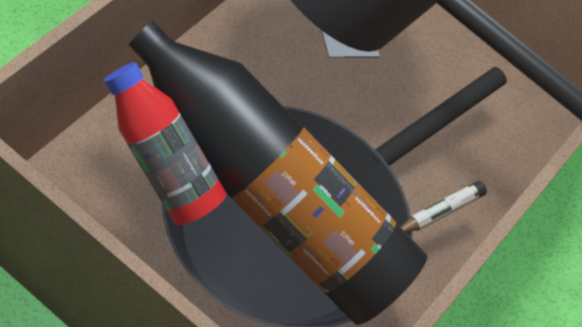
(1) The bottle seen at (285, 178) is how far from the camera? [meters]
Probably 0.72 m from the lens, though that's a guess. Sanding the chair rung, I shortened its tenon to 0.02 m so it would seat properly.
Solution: That's 1 m.
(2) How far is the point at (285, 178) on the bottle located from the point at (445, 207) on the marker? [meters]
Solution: My estimate is 0.21 m.
